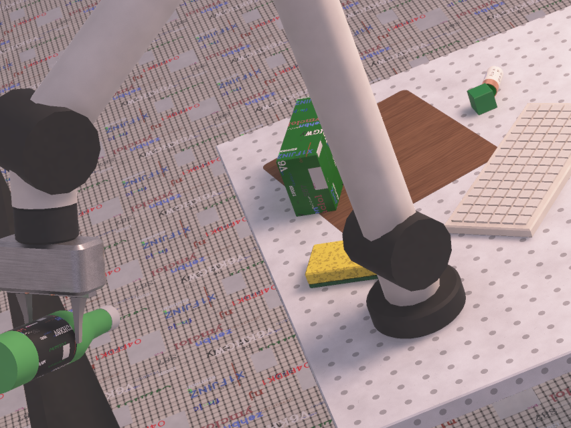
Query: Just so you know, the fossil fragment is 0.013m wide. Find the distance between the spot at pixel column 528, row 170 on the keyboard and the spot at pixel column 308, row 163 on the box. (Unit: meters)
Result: About 0.31m.
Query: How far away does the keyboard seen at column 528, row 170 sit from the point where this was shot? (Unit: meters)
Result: About 2.56m.
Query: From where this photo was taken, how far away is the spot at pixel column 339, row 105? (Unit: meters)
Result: About 2.2m.
